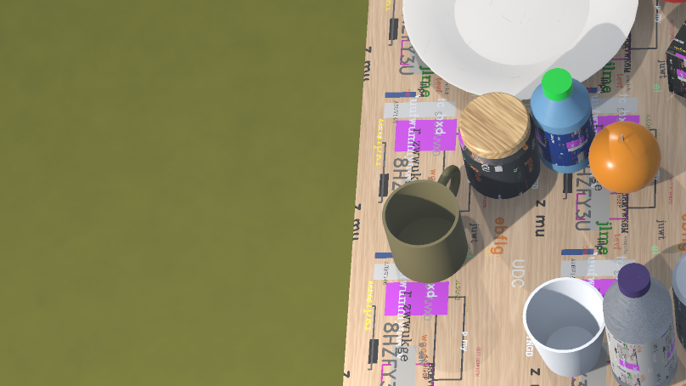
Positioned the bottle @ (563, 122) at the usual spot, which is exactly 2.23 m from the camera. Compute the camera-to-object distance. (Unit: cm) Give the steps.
Depth = 223.0 cm (as stated)
No estimate is needed, so the answer is 223.0 cm.
